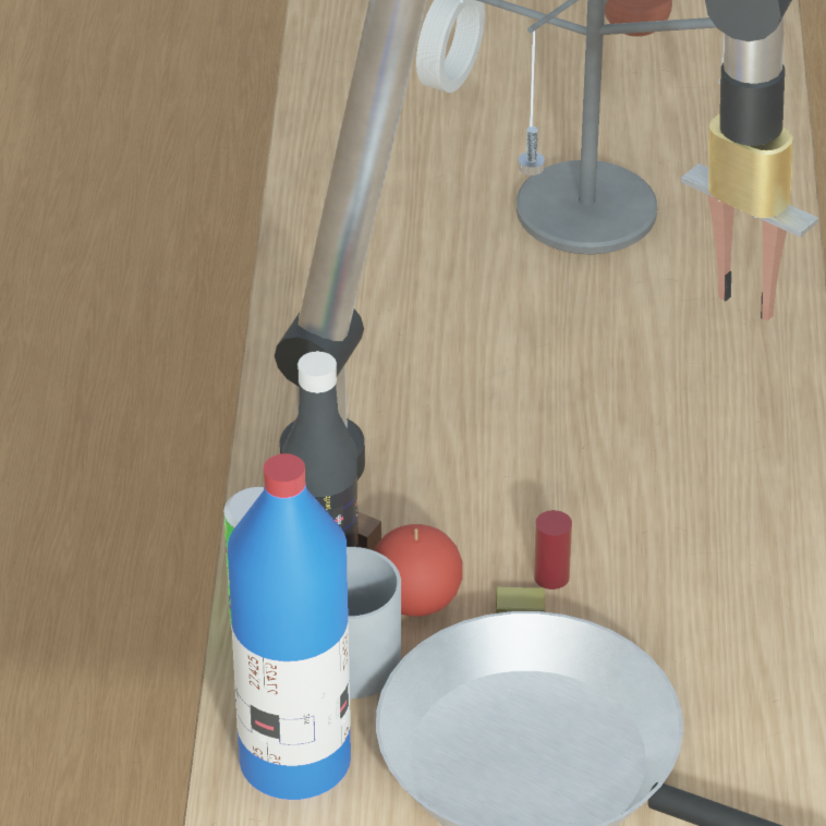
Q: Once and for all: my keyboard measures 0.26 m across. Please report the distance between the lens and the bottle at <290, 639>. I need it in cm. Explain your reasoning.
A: Physical size ≈ 8.6 cm
Edges: (232, 628), (348, 624)
Apparent size = √((348 − 232)² + (628 − 624)²) = 116 px
Focal length ≈ 3070 px
Depth = focal length × physical size ÷ apparent size = 3070 × 8.6 ÷ 116 = 227.6 cm
